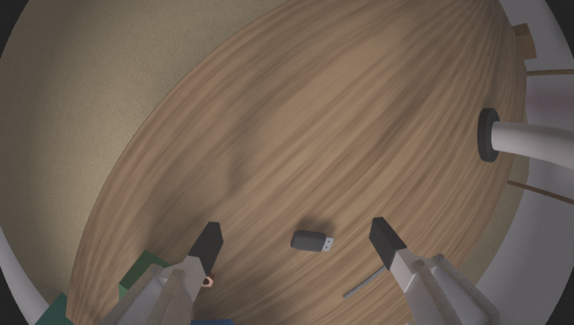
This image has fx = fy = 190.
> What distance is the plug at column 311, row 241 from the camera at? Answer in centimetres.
About 14.7 centimetres.
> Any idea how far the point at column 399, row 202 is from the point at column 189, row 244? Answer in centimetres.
About 20.5 centimetres.
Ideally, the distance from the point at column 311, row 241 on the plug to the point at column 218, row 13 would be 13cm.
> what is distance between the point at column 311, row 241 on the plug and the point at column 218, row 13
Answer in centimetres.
About 96.8 centimetres.
